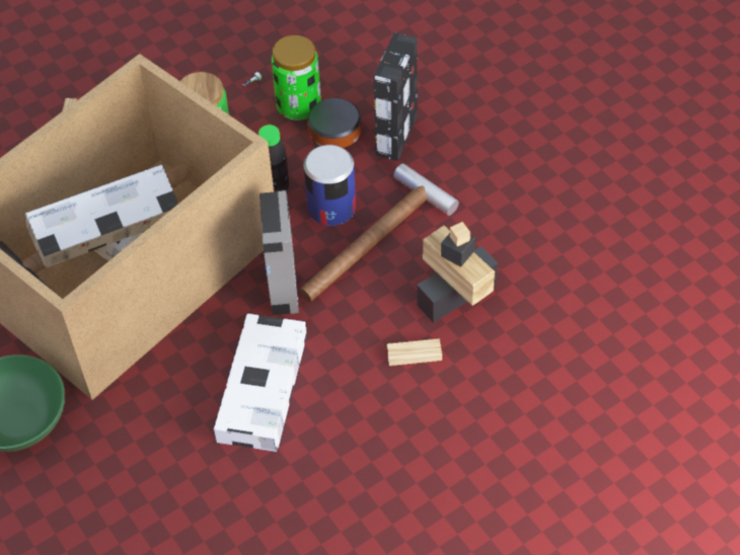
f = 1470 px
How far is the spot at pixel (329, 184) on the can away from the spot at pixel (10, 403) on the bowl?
0.55 metres
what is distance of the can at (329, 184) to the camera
2.15 metres
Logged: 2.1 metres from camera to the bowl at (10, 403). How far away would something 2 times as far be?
4.2 metres
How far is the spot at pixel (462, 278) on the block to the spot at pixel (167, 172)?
0.5 metres
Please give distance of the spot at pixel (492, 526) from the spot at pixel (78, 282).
0.73 metres
